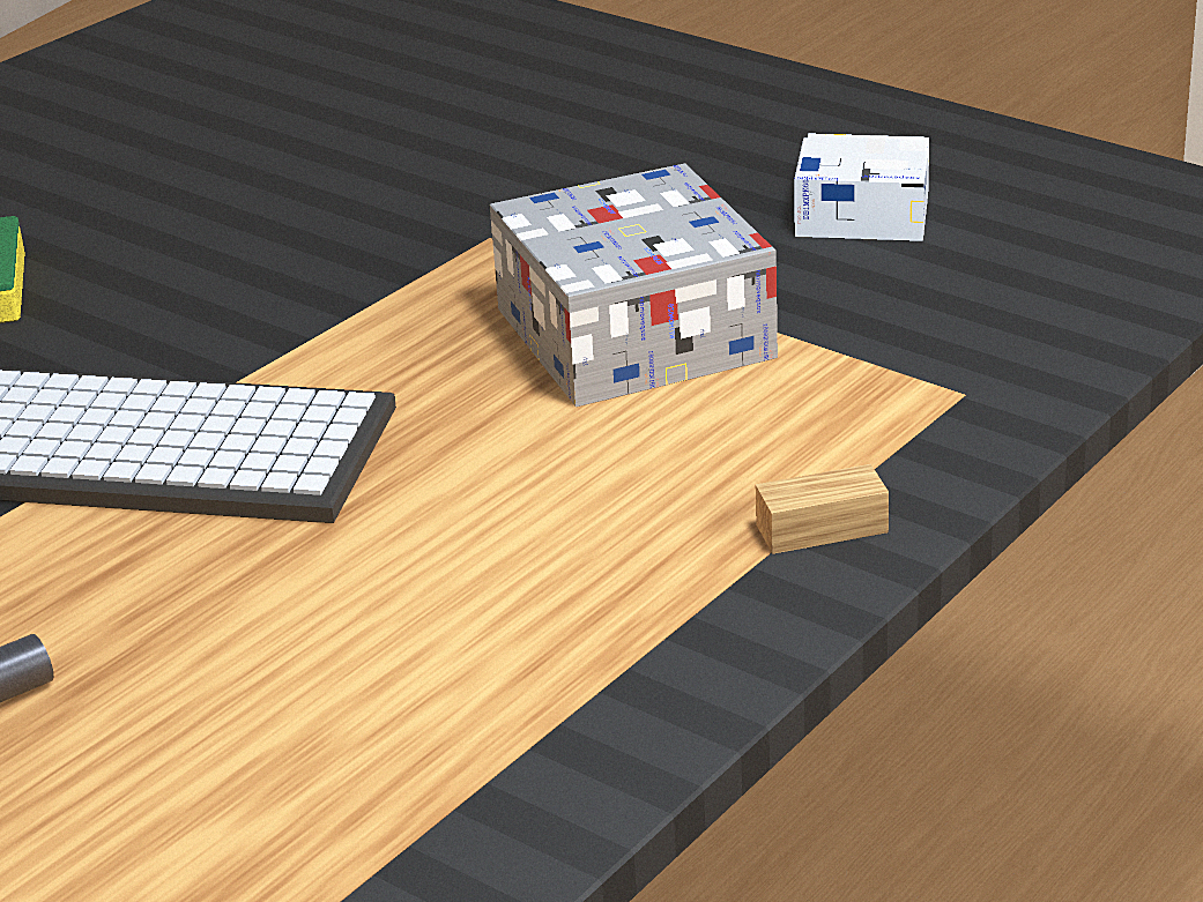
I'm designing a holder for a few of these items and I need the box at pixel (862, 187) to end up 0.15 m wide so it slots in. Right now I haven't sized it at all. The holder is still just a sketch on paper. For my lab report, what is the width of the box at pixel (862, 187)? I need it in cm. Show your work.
Distance from the camera ≈ 166.5 cm
Opposite edges: (794, 185), (927, 189)
Span in pixels = √((927 - 794)² + (189 - 185)²) = 133 px
Focal length ≈ 2400 px
Actual span = distance from the camera · span in pixels / focal length = 166.5 · 133 / 2400 = 9.2 cm
